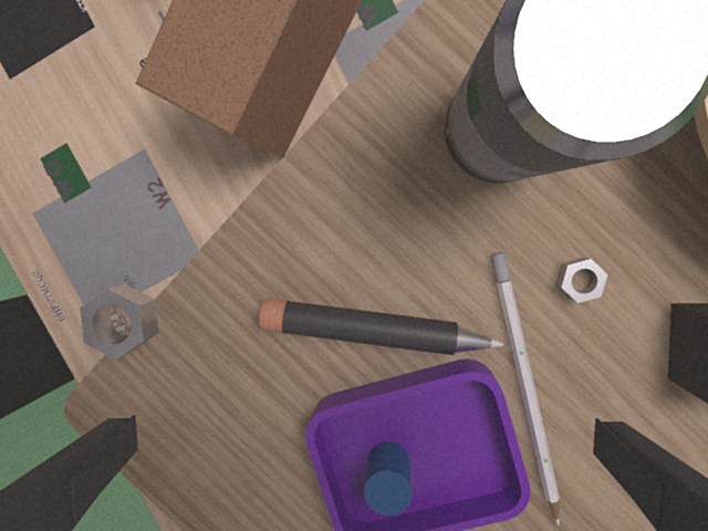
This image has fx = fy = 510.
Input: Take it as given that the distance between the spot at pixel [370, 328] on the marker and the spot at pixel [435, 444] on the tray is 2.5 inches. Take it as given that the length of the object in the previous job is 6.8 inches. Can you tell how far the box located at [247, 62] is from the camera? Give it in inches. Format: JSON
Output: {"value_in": 5.8}
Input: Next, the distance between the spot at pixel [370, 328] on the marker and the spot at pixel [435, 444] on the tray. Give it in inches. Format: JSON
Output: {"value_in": 2.5}
